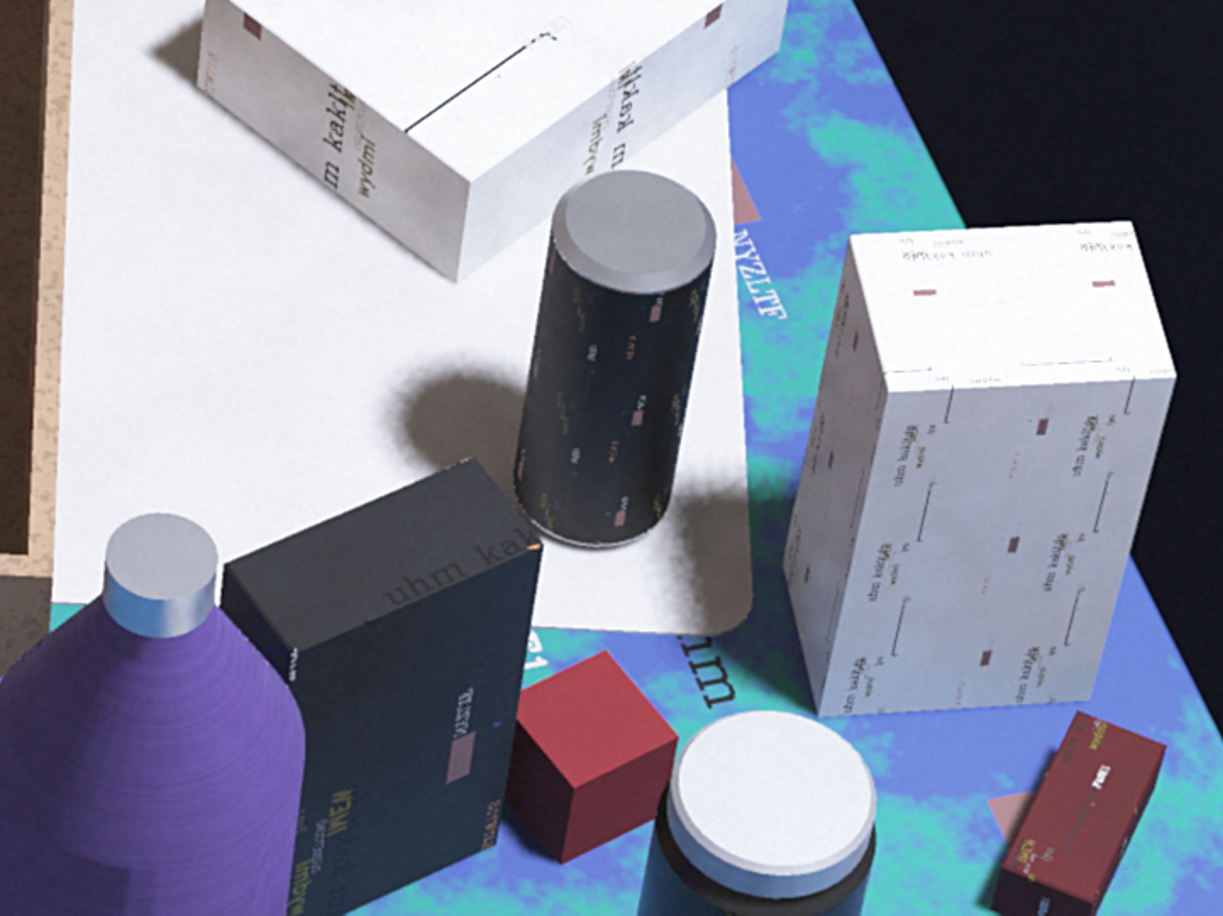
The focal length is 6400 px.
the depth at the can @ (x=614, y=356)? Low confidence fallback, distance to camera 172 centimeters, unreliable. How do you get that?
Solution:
True size ~ 5.2 cm
Opposite edges: (532, 344), (693, 371)
Size in pixels = sqrt((693 - 532)**2 + (371 - 344)**2) = 163 px
Distance from the camera = focal length * true size / size in pixels = 6400 * 5.2 / 163 = 204.2 cm
